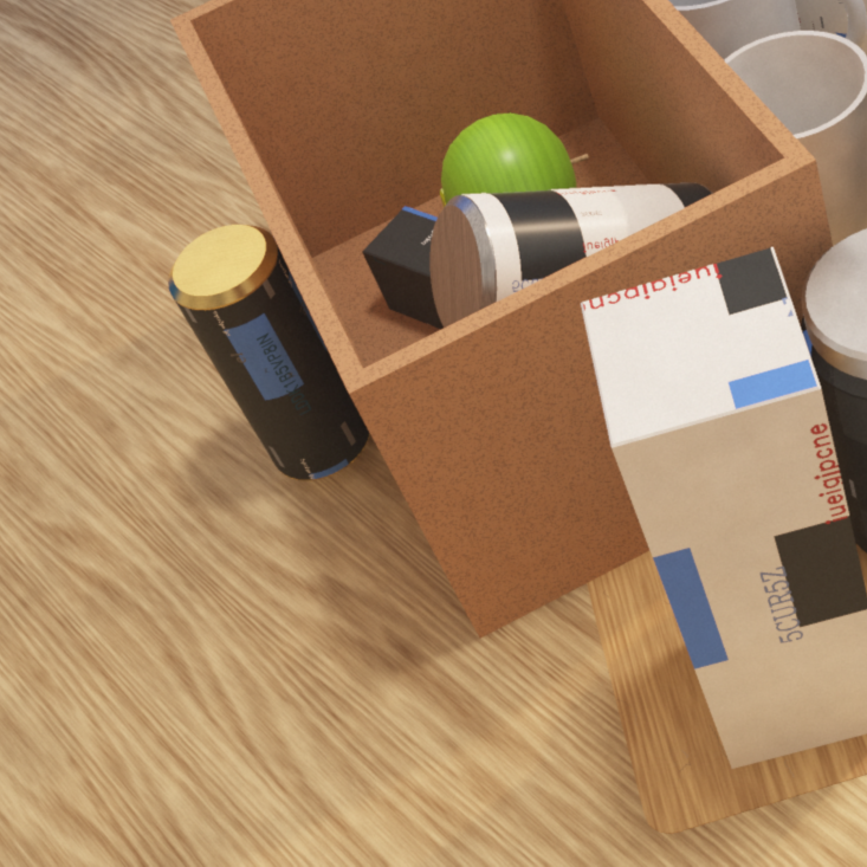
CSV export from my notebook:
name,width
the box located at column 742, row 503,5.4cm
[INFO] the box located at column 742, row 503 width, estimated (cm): 5.4
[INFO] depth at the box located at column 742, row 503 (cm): 45.4
